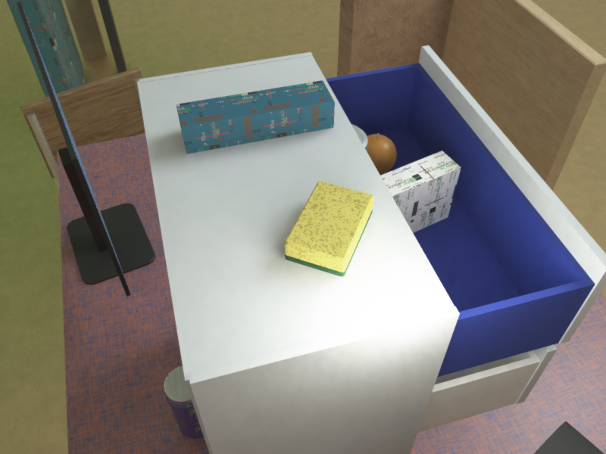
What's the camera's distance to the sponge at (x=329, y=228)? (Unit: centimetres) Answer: 53.2
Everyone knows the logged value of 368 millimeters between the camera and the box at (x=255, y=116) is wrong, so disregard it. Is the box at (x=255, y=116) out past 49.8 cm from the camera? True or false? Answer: true
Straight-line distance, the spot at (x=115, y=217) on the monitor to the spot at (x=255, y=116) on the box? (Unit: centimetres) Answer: 88.1
